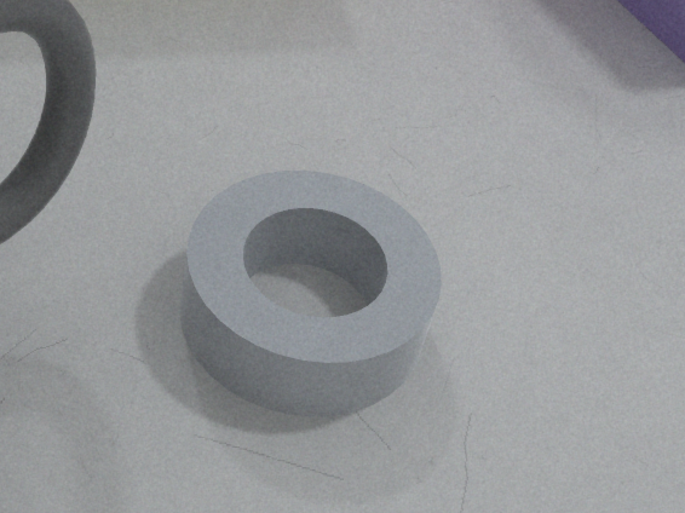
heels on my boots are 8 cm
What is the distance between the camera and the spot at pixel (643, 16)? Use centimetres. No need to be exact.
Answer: 41 cm
